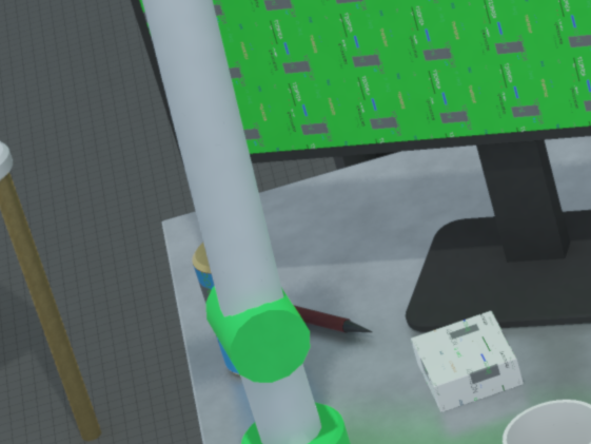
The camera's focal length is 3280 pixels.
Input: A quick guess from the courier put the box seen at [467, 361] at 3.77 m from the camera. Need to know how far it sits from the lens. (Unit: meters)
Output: 2.85 m
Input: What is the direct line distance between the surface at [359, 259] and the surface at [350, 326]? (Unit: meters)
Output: 0.12 m
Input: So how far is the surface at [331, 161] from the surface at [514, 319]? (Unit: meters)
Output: 2.03 m
